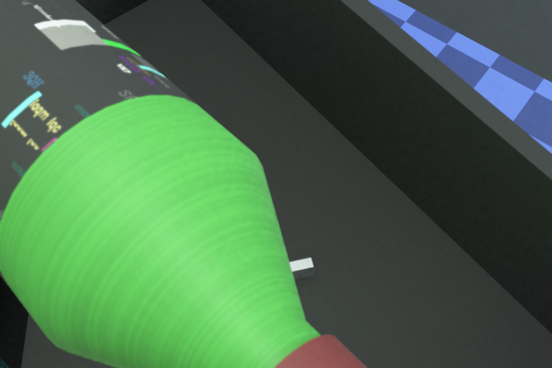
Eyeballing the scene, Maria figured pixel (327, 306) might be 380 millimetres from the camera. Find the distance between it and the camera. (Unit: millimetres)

280

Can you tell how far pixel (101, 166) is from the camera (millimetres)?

164

